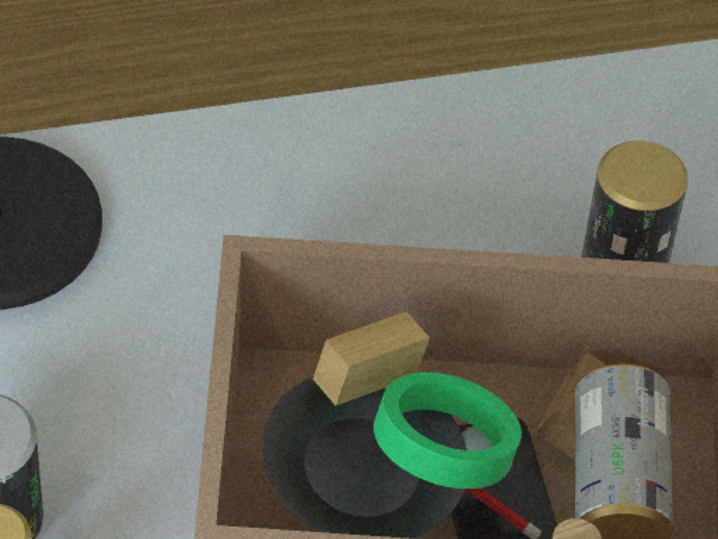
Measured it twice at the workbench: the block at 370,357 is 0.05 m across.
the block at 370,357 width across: 0.05 m
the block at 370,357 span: 0.09 m
